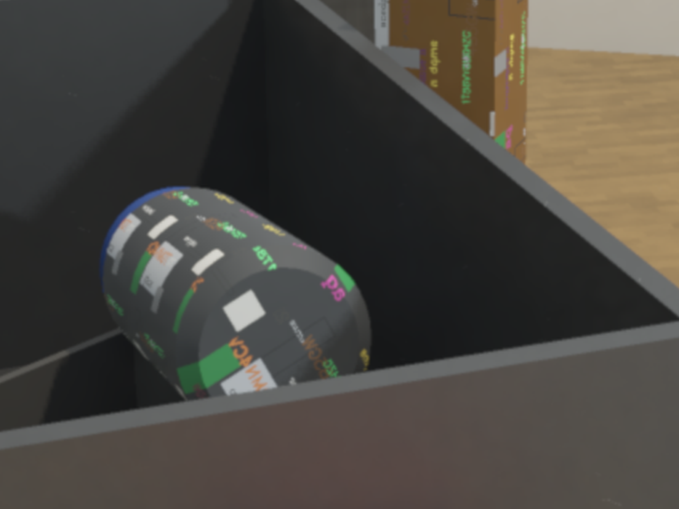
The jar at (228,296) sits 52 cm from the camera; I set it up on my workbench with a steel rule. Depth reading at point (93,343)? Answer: ~63.4 cm.
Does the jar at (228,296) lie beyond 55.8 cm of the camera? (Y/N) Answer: N.
